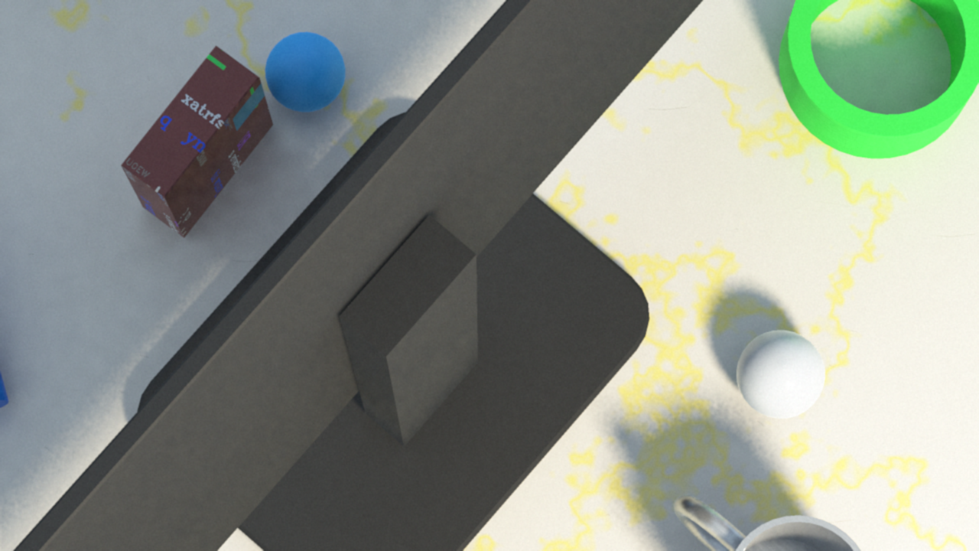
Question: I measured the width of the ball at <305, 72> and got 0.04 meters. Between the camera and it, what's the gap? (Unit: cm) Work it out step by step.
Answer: Real span = 4.0 cm, as given
Endpoints: (265, 72), (345, 72)
Apparent span = 345 - 265 = 80 px
Focal length ≈ 3010 px
Distance from the camera = focal length × real span / apparent span = 3010 × 4.0 / 80 = 150.5 cm
